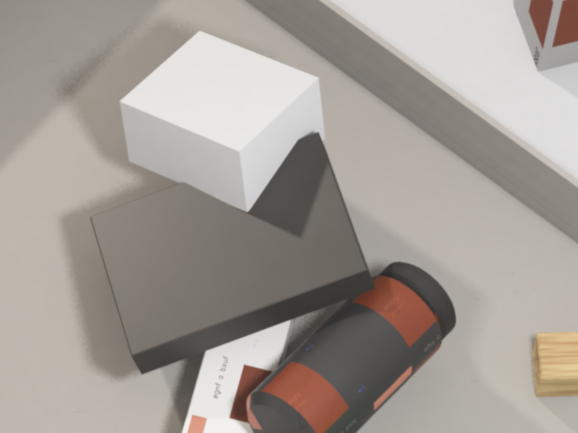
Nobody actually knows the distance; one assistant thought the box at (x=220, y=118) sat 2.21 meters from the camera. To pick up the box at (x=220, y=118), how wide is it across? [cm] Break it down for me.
Distance ≈ 203.6 cm
Endpoints: (139, 83), (291, 148)
Apparent size = sqrt((291 - 139)^2 + (148 - 83)^2) = 165 px
Focal length ≈ 3140 px
Actual size = distance * apparent size / focal length = 203.6 * 165 / 3140 = 10.7 cm
